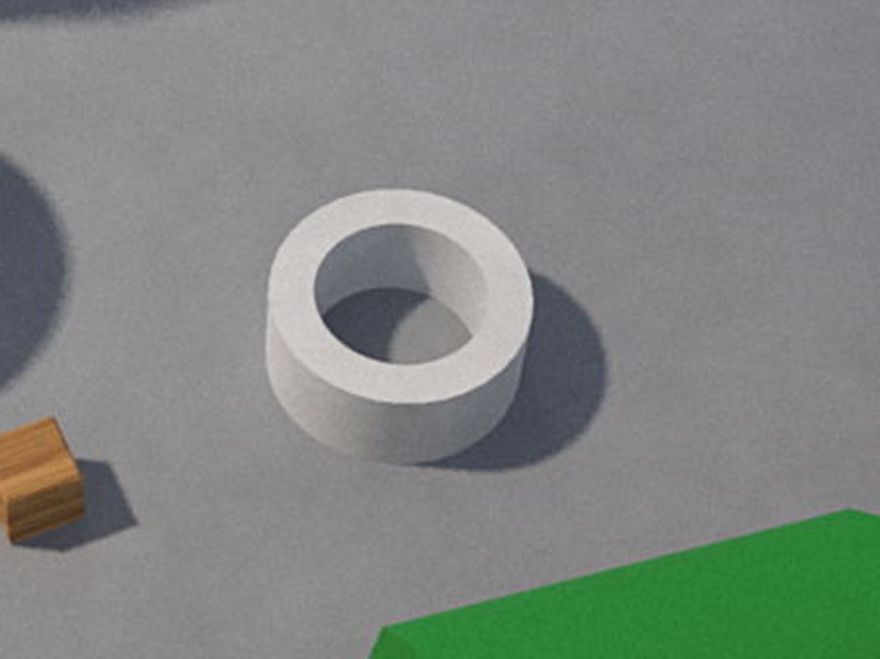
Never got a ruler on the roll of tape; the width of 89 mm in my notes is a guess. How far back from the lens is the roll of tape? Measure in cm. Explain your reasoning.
True size ~ 11.1 cm
Edge pixels: (268, 310), (525, 343)
Size in pixels = sqrt((525 - 268)**2 + (343 - 310)**2) = 259 px
Focal length ~ 2490 px
Distance from the camera = focal length * true size / size in pixels = 2490 * 11.1 / 259 = 106.7 cm
